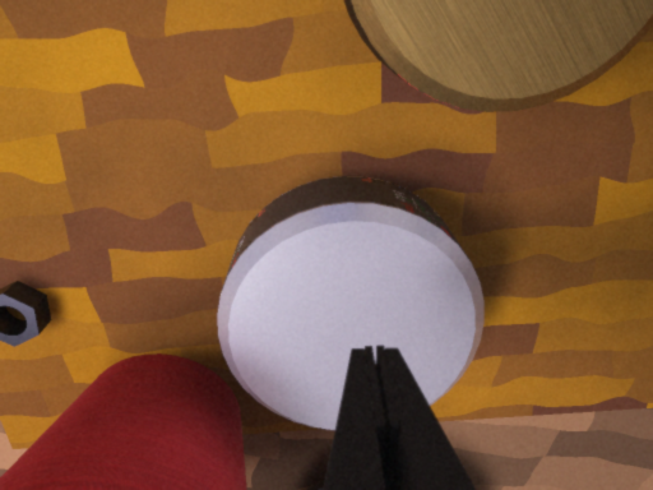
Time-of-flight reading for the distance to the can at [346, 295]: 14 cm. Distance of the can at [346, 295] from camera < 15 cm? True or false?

true

